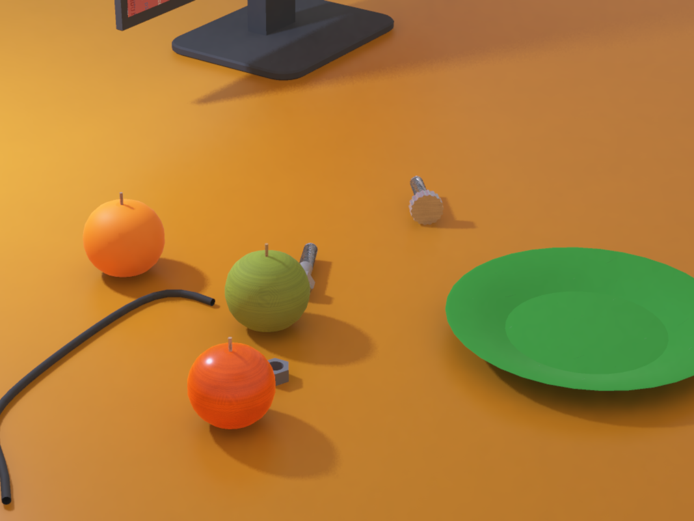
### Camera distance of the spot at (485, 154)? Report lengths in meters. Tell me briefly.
Its depth is about 1.489 m.

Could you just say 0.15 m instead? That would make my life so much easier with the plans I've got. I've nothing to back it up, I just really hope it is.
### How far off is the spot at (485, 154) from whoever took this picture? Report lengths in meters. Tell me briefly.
Depth: 1.489 m.

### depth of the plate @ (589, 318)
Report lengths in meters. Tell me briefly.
The camera is 1.211 m from the plate @ (589, 318).

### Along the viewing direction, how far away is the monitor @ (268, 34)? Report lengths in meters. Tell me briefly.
About 1.743 m.

